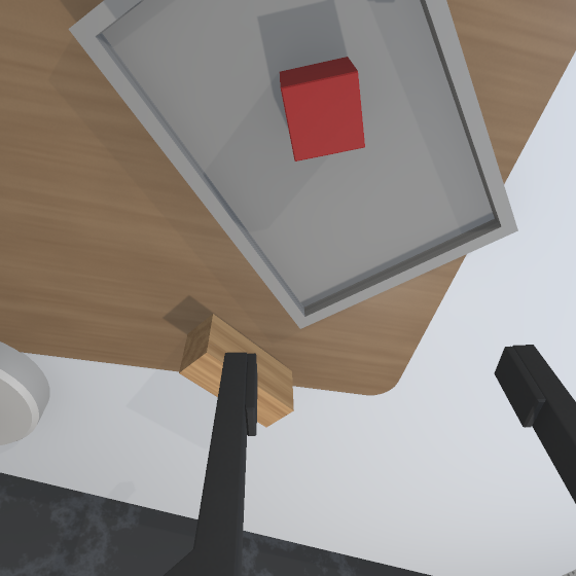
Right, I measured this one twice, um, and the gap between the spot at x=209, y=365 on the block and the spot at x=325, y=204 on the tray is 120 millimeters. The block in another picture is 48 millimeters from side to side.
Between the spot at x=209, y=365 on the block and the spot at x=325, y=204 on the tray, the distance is 120 millimeters.
